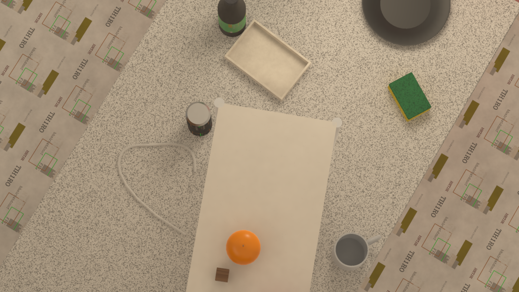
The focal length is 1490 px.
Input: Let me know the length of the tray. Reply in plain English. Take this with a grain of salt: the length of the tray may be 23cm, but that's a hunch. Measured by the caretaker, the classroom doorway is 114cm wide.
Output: The span of the tray along its longest direction is 16cm.
